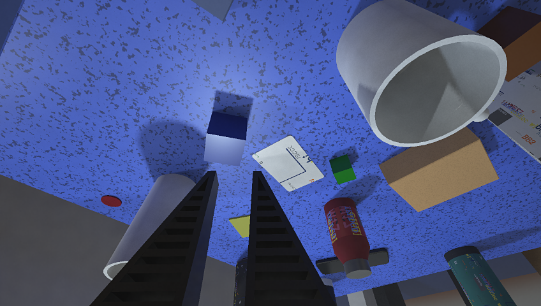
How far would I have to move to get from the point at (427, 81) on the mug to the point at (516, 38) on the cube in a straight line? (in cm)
5.7 cm
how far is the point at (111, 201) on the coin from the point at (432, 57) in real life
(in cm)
39.4 cm
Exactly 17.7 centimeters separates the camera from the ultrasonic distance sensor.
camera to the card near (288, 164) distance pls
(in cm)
28.1 cm
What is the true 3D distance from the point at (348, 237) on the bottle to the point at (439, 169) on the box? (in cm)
12.8 cm
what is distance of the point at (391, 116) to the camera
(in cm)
17.4 cm
